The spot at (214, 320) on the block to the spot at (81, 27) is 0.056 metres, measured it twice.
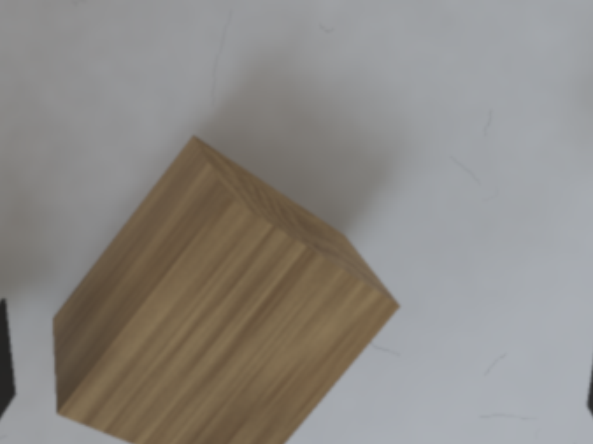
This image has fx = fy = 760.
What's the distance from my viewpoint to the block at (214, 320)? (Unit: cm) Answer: 13.2
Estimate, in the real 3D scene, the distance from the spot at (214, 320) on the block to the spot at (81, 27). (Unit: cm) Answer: 5.6
